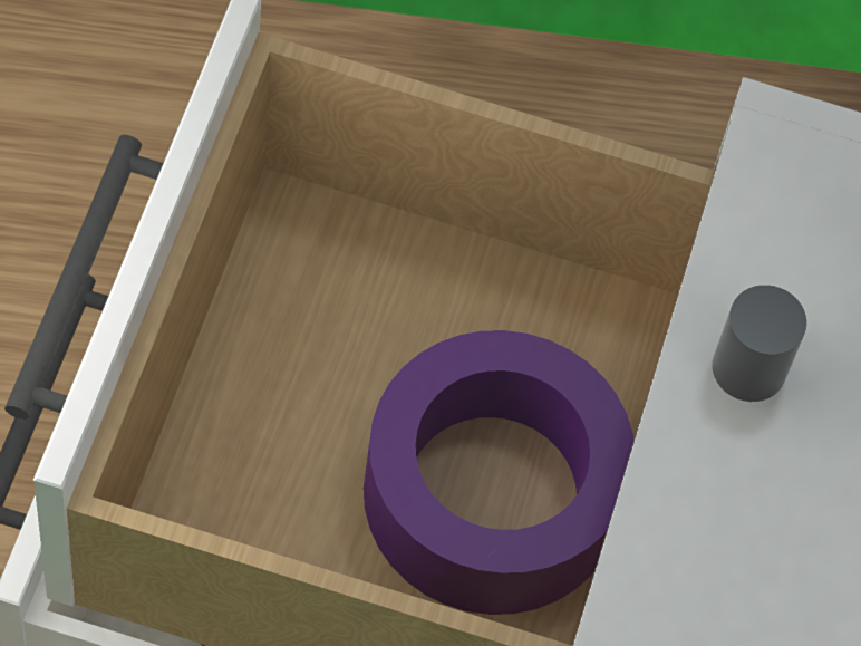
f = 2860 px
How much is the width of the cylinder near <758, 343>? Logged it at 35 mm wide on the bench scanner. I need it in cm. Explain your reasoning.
Physical size = 3.5 cm (your figure)
No estimate is needed, so the answer is 3.5 cm.
